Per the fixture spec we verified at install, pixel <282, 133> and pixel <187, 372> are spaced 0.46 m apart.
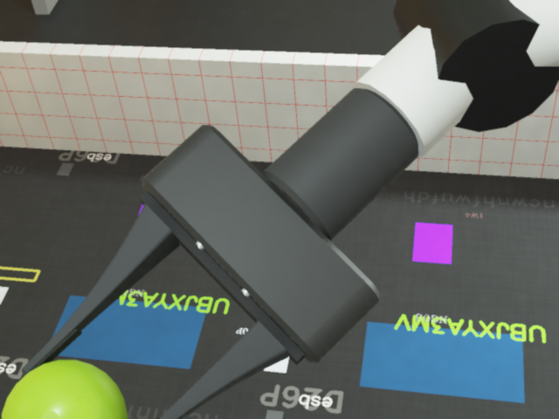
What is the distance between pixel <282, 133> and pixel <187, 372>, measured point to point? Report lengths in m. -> 0.46 m
